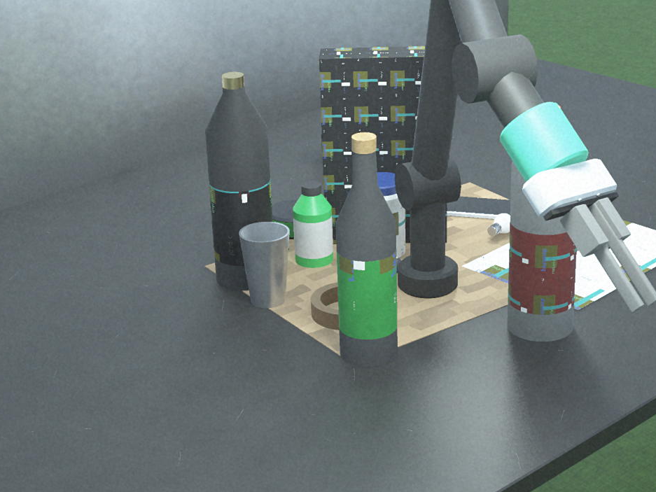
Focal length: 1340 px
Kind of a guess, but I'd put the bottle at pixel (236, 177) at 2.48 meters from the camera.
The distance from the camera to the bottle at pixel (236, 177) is 1.87 meters.
